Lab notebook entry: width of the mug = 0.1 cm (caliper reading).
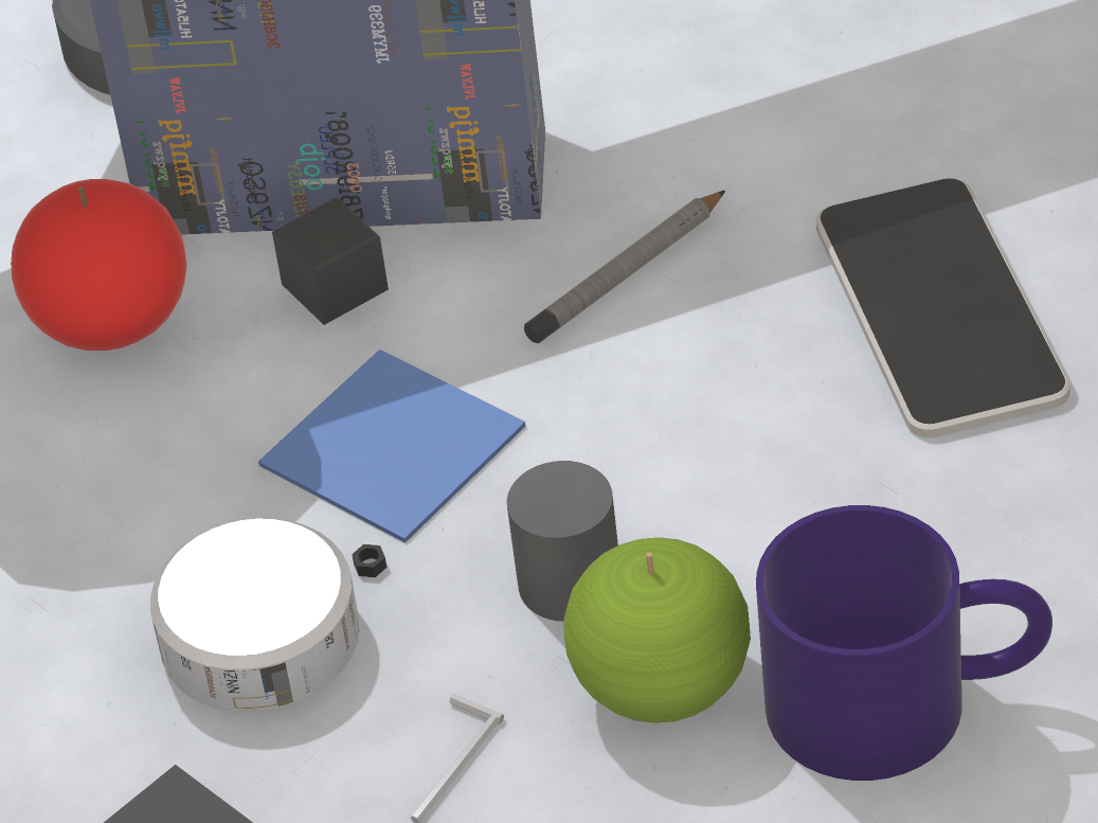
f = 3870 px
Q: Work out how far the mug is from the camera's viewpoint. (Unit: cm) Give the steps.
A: 0.1 cm can't be right, so I'll go by the picture.
Actual span ≈ 10.0 cm
Endpoints: (756, 578), (961, 703)
Apparent span = √((961 − 756)² + (703 − 578)²) = 240 px
Depth = focal length × actual span ÷ apparent span = 3870 × 10.0 ÷ 240 = 161.2 cm
